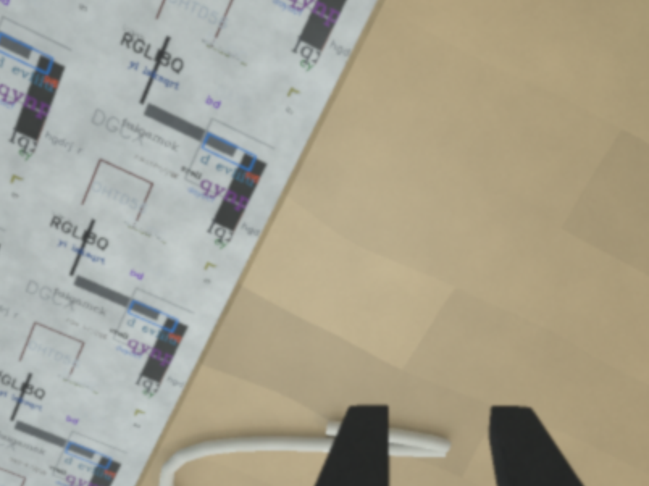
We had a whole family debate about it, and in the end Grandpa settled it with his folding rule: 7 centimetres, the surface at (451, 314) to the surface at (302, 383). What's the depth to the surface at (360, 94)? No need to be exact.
26 centimetres.
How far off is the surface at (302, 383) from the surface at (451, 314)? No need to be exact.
7 centimetres.
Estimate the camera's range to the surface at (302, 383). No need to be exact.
31 centimetres.
